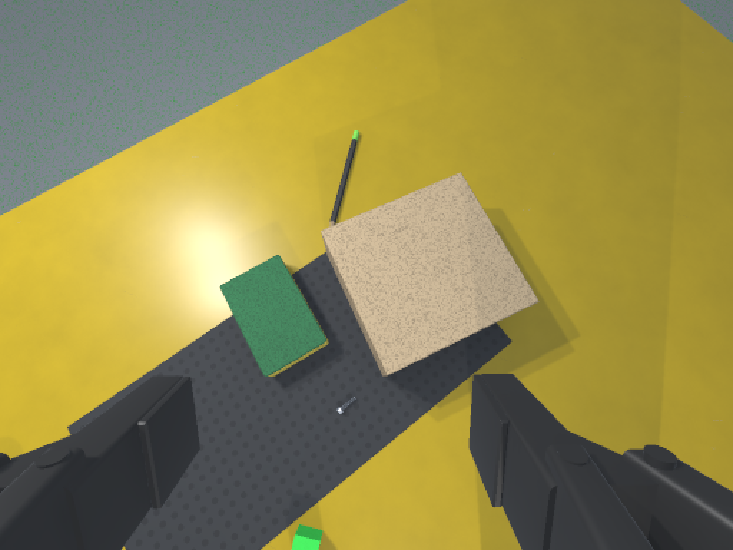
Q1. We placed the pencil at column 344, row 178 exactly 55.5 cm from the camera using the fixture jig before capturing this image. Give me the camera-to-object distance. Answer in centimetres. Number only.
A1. 55.5

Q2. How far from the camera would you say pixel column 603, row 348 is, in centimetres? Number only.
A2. 49.7

